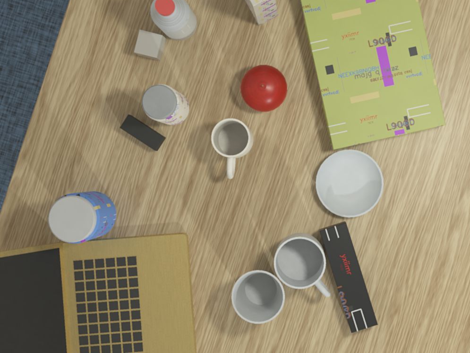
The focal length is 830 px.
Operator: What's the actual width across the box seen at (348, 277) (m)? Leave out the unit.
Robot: 0.05
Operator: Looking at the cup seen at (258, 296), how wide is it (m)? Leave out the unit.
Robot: 0.09
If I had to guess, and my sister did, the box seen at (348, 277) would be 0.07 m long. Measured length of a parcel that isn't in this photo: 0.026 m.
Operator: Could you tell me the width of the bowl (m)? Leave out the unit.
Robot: 0.12
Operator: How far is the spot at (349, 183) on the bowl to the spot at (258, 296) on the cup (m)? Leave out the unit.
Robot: 0.26
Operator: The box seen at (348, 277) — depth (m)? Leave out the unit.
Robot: 1.44
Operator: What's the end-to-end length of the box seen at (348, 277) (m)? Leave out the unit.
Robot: 0.19
